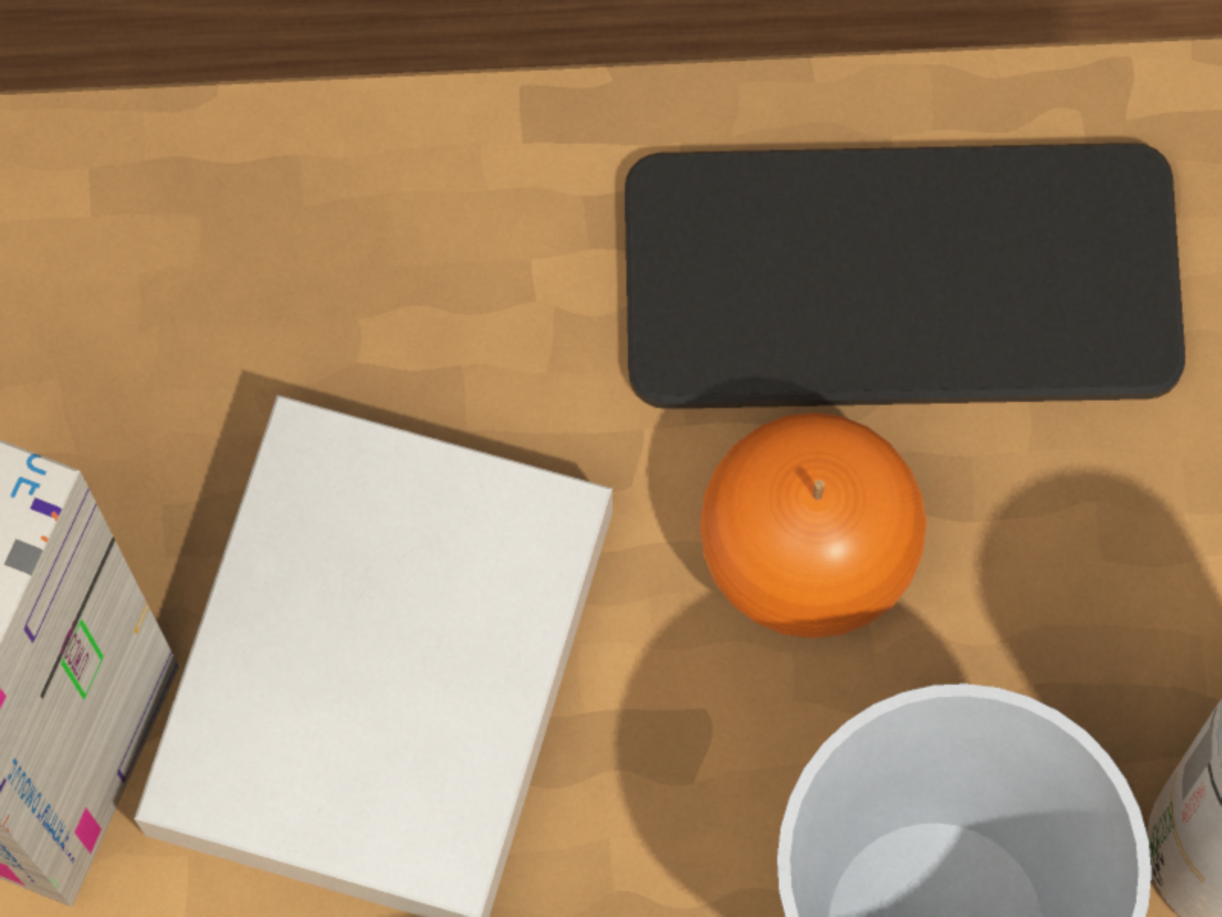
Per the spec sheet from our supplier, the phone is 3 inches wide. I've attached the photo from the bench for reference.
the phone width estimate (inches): 3
